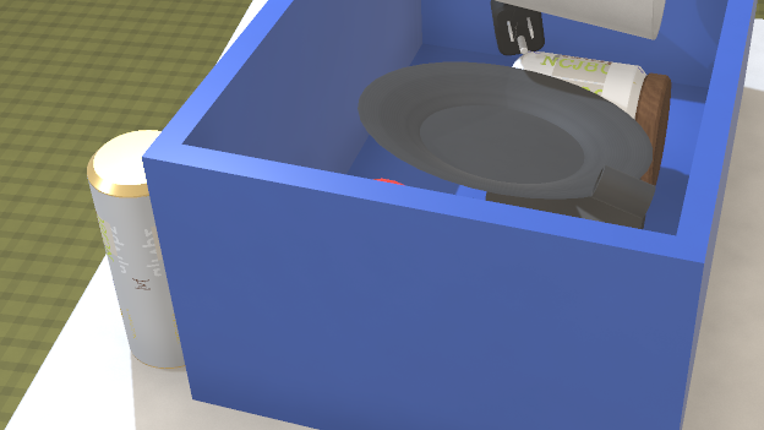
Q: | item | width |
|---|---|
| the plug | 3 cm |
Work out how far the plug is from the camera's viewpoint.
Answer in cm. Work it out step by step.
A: Actual span = 3.0 cm (given)
Edges: (495, 27), (541, 21)
Span in pixels = sqrt((541 - 495)**2 + (27 - 21)**2) = 46 px
Focal length ~ 1210 px
Distance = focal length * actual span / span in pixels = 1210 * 3.0 / 46 = 78.9 cm
